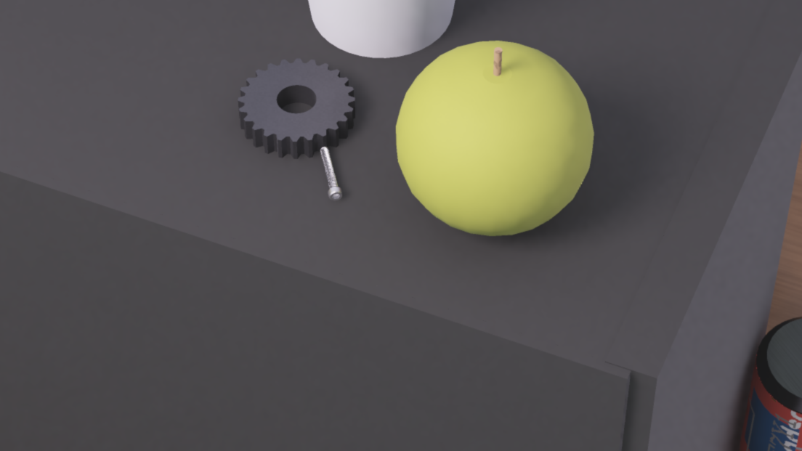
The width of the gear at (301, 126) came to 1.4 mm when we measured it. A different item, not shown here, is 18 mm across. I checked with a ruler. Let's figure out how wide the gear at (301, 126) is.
That 1.4 mm doesn't fit this picture. I'd estimate 39 mm.
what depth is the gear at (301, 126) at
749 mm
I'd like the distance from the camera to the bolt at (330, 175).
741 mm
